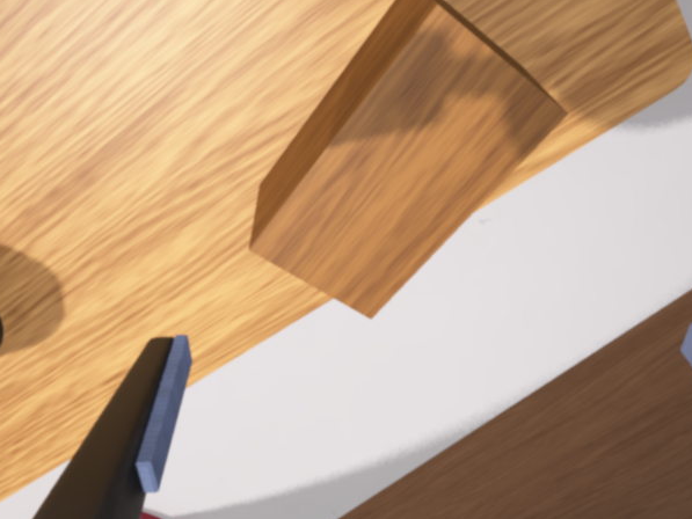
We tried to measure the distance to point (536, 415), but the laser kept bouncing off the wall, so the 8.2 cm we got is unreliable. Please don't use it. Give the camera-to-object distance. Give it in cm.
Estimated at 135 cm.

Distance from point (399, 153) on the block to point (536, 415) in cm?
Just about 129.5 cm.

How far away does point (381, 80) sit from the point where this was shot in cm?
16.4 cm, roughly.

